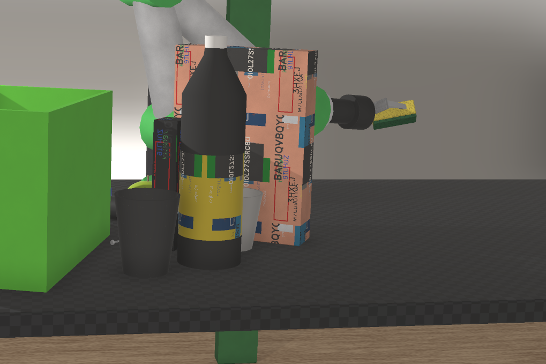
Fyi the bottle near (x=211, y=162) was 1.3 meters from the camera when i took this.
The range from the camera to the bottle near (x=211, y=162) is 1.3 meters.
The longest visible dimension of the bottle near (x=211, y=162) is 0.3 meters.
